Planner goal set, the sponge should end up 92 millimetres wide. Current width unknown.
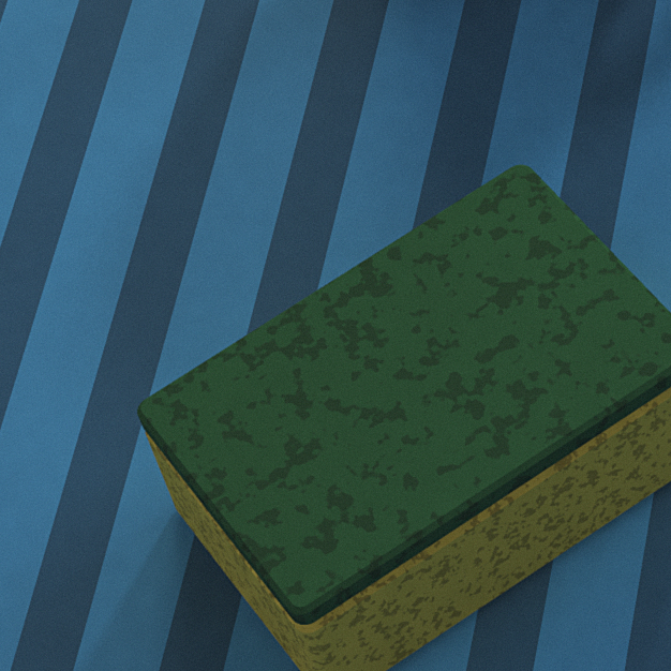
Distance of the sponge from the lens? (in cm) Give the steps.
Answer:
Actual size: about 7.0 cm
Opposite edges: (338, 277), (534, 571)
Size in pixels = sqrt((534 - 338)^2 + (571 - 277)^2) = 353 px
Focal length: about 3000 px
Depth = focal length * actual size / size in pixels = 3000 * 7.0 / 353 = 59.5 cm
